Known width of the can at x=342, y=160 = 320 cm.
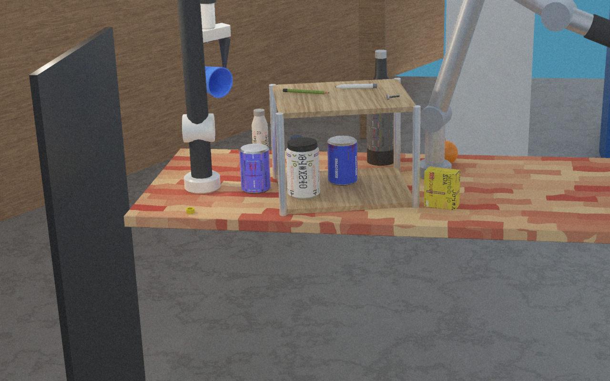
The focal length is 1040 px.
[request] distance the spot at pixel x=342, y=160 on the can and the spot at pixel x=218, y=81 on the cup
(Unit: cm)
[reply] 62 cm.
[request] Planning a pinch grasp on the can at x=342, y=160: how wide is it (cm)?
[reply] I think there's been a mix-up: it looks like 7 cm, not 320 cm.
